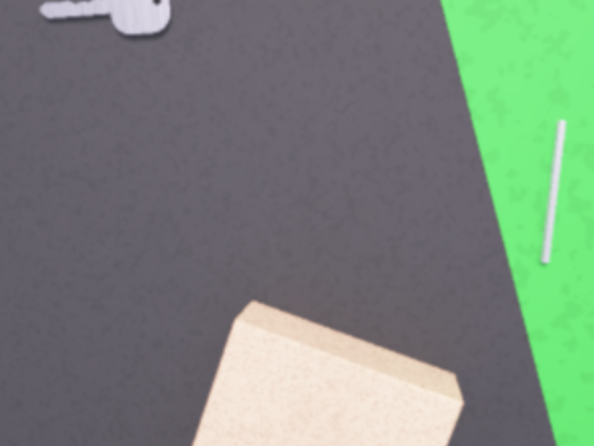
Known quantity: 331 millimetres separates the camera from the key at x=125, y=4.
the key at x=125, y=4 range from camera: 331 millimetres
